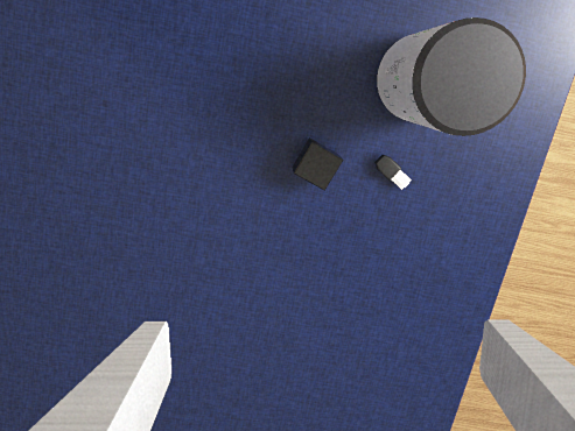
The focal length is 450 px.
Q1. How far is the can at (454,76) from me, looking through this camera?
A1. The camera is separated from the can at (454,76) by 28 cm.

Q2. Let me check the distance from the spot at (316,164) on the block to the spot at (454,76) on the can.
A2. The 3D distance between the spot at (316,164) on the block and the spot at (454,76) on the can comes to 13.3 cm.

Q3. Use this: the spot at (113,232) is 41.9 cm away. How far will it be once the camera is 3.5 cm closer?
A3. That would be 38.4 cm.

